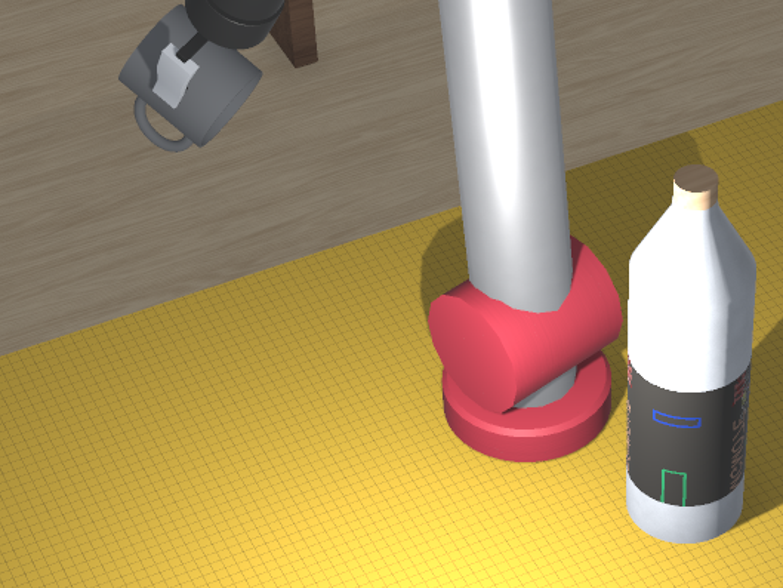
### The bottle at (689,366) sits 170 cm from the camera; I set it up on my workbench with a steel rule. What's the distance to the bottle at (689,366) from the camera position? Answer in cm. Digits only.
170

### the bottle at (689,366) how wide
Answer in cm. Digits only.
8

